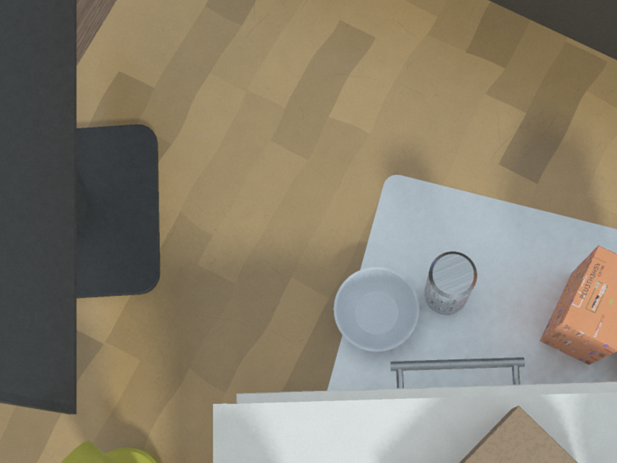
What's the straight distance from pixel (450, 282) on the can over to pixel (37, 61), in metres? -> approximately 0.504 metres
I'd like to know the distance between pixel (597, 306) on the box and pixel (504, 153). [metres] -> approximately 0.281 metres
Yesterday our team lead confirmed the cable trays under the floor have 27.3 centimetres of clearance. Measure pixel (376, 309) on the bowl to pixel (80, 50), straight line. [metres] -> approximately 1.361 metres
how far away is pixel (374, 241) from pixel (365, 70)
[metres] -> approximately 0.226 metres
